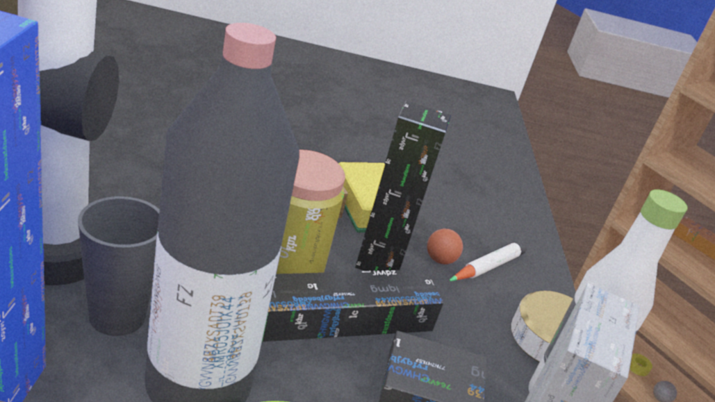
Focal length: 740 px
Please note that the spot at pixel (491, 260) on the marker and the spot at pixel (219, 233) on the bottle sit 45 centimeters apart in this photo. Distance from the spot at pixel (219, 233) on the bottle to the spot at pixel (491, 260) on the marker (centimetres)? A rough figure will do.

45 centimeters

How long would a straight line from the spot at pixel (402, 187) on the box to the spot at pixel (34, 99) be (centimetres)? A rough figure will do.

It comes to 38 centimeters.

